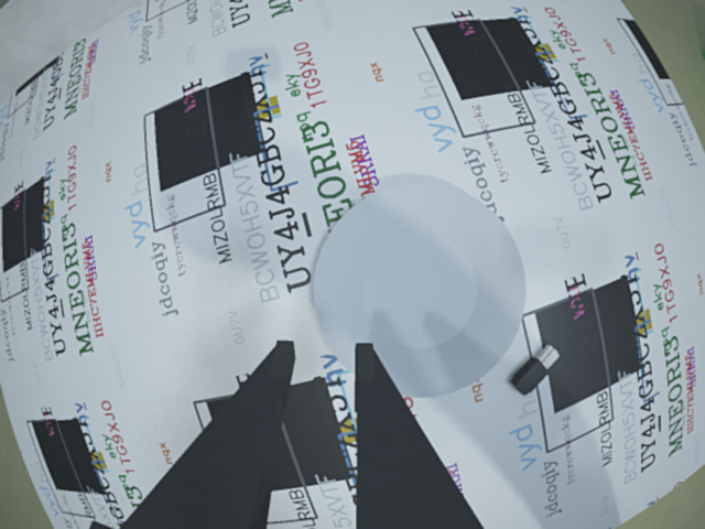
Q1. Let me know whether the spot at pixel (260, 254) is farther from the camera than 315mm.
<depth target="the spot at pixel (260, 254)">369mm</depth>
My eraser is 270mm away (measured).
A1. yes

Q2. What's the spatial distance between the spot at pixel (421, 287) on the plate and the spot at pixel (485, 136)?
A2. Straight line: 188mm.

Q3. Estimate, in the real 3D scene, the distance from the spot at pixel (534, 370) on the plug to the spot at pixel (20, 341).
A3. Straight line: 725mm.

